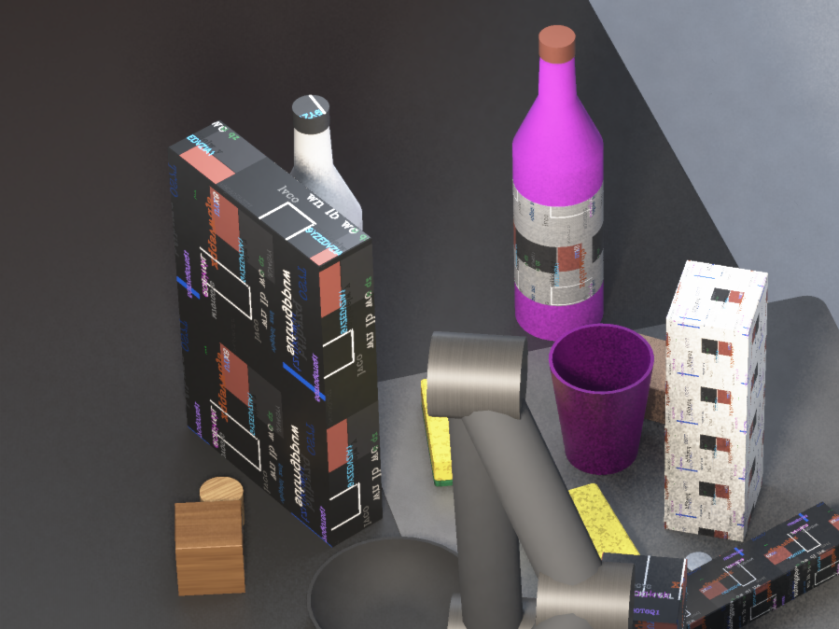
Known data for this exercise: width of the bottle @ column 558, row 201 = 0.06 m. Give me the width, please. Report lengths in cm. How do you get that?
Real size = 6.0 cm (as stated)
Answer: 6.0 cm
